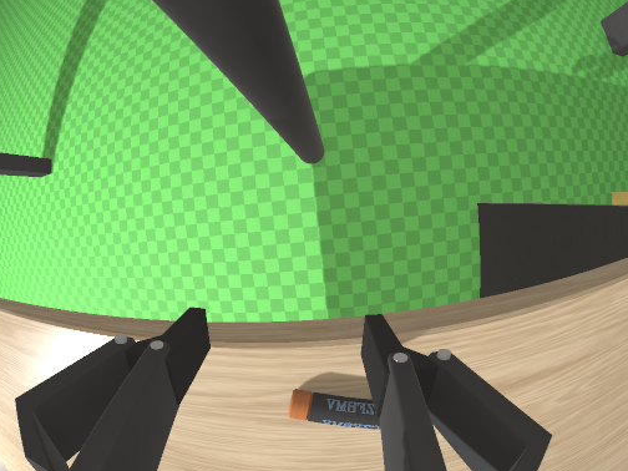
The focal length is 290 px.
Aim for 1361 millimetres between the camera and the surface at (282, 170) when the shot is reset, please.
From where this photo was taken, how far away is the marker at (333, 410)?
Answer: Measured from the camera, the marker at (333, 410) is 114 millimetres away.
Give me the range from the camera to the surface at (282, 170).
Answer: The surface at (282, 170) is at a depth of 993 millimetres.
